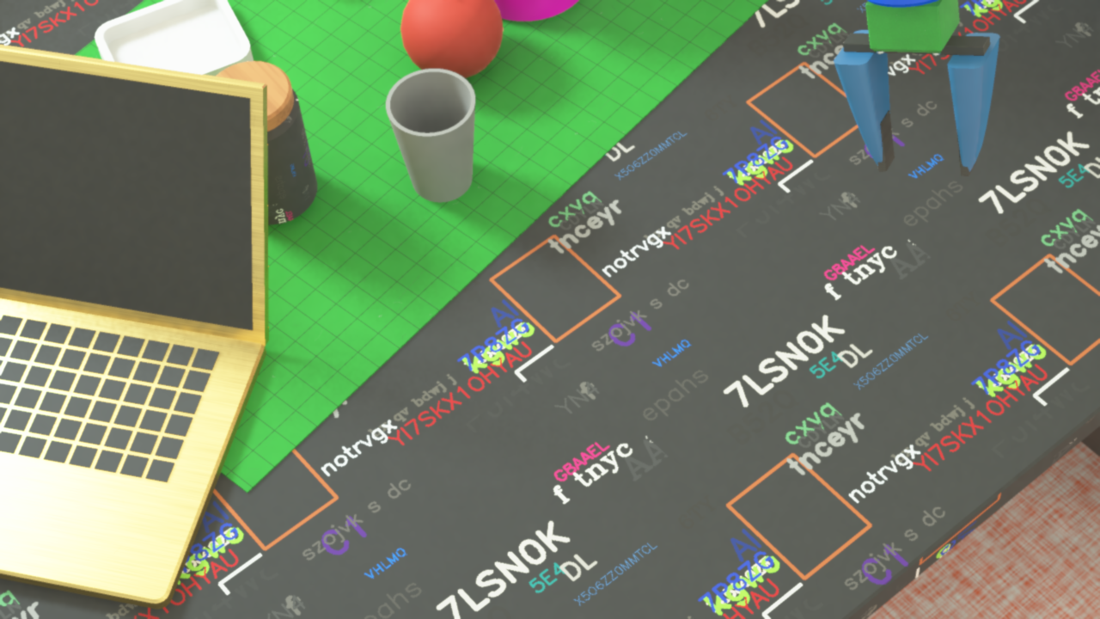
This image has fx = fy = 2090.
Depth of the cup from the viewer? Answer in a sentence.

Seen from the camera, the cup lies at a depth of 158 cm.

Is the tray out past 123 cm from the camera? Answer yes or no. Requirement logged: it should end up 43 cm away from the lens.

Yes.

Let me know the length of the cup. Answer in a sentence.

The span of the cup along its longest direction is 10 cm.

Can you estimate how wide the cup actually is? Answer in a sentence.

The cup has a width of 6 cm.

